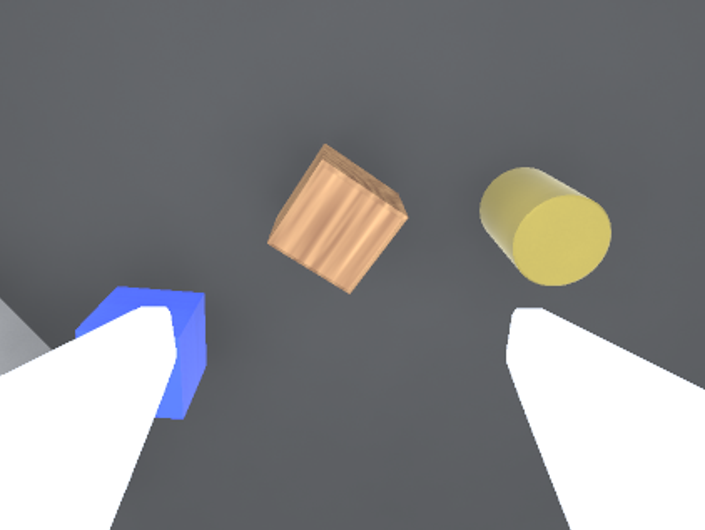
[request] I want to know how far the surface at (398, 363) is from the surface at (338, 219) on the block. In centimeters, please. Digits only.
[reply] 7.9
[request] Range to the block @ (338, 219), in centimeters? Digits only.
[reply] 14.2
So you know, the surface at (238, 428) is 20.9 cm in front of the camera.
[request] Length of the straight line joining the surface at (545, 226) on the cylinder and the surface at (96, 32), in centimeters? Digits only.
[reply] 14.4
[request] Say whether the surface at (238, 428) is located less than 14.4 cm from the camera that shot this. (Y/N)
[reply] N
